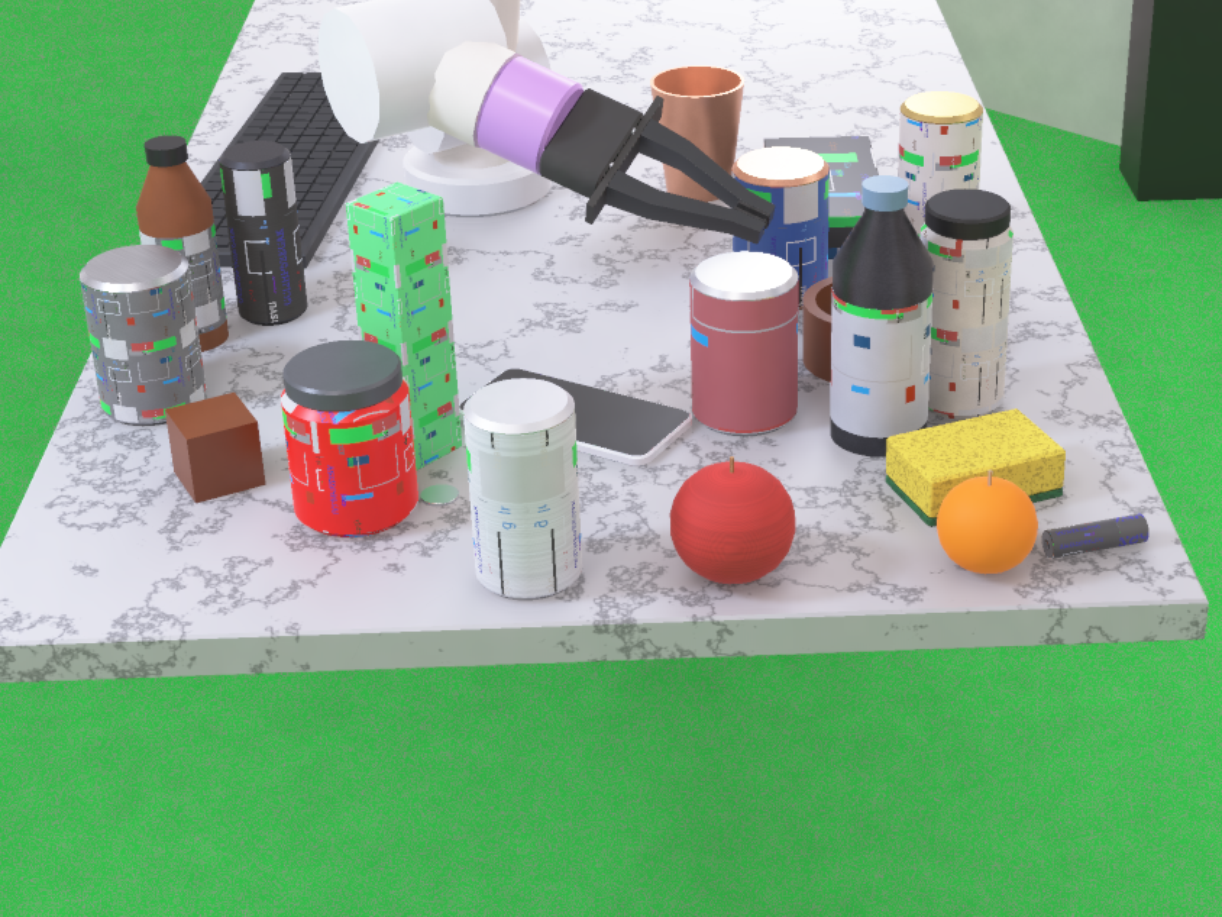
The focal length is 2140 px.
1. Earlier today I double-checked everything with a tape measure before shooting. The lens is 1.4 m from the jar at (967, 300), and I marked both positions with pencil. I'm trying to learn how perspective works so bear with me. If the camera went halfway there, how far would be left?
It works out to 0.7 m.
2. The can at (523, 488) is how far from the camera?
It's 1.22 m away.
